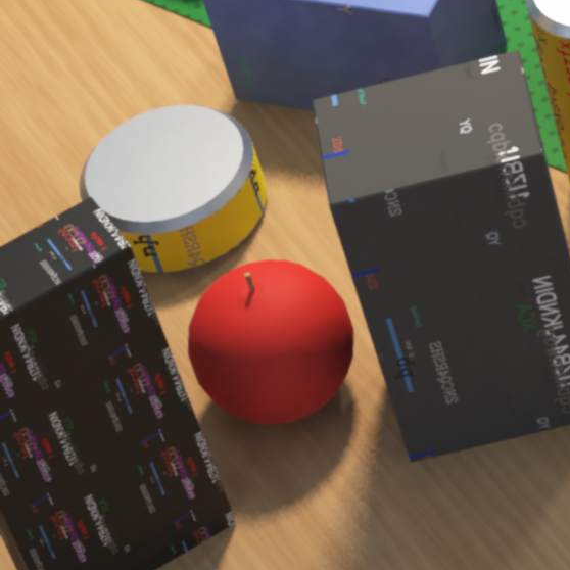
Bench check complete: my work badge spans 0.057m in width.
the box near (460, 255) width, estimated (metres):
0.09
